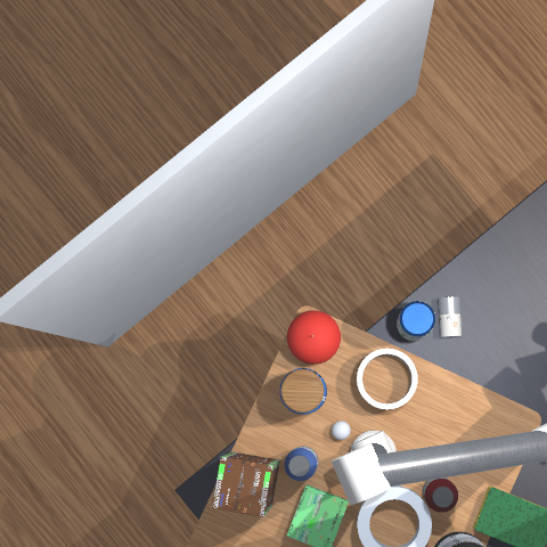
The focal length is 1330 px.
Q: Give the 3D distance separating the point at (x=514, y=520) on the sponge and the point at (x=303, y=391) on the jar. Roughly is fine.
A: About 38 cm
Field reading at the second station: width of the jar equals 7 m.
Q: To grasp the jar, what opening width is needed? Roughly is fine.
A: It looks closer to 7 cm, so I'd double-check that 7 m.
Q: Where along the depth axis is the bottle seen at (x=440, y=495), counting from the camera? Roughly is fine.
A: About 196 cm
